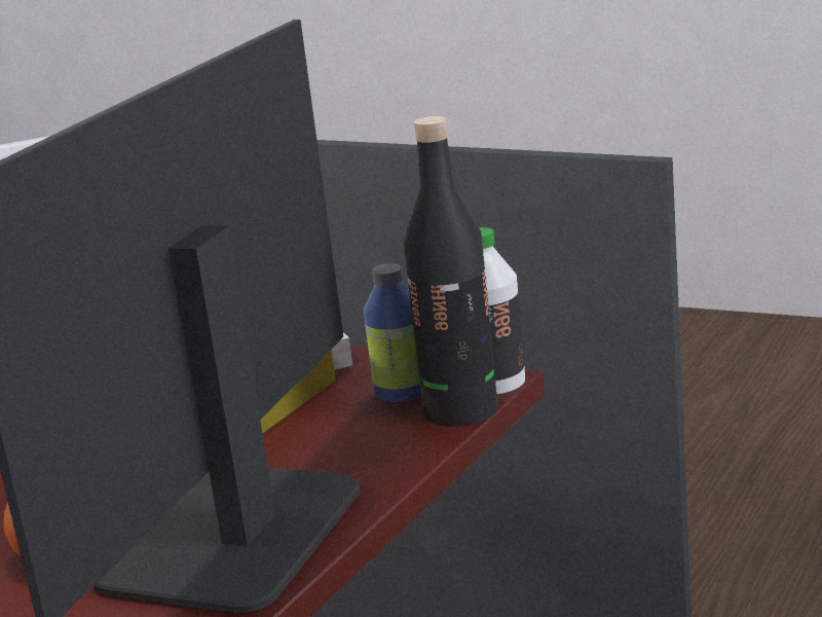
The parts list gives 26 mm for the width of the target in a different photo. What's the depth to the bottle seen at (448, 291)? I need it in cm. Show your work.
True size ≈ 7.5 cm
Edges: (407, 275), (484, 267)
Size in the image = √((484 - 407)² + (275 - 267)²) = 77 px
Focal length ≈ 1420 px
Distance from the camera = focal length · true size / size in the image = 1420 · 7.5 / 77 = 138.3 cm
